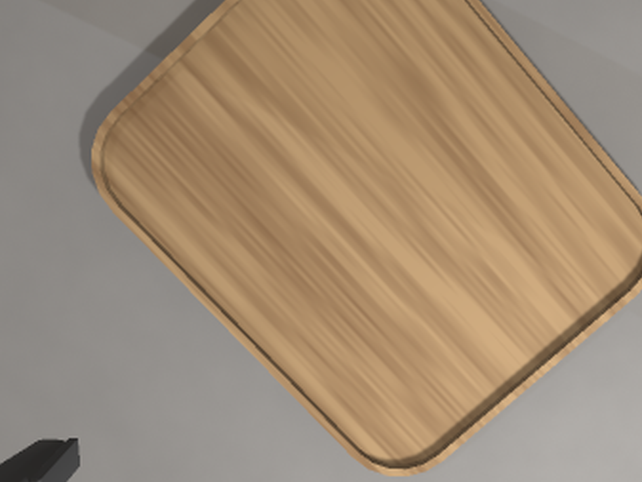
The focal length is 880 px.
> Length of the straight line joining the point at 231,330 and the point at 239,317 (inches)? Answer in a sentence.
Between the point at 231,330 and the point at 239,317, the distance is 0.4 in.
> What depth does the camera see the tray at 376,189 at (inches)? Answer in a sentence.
The tray at 376,189 sits 17.4 in from the camera.
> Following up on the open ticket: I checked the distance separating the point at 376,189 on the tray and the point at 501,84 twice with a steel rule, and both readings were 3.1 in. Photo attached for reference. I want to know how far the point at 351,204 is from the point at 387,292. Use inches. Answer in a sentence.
A string stretched from the point at 351,204 to the point at 387,292 would measure 1.9 in.
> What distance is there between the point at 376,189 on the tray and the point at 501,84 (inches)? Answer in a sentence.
Between the point at 376,189 on the tray and the point at 501,84, the distance is 3.1 in.
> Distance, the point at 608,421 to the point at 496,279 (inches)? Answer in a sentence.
The direct distance between the point at 608,421 and the point at 496,279 works out to 3.9 in.
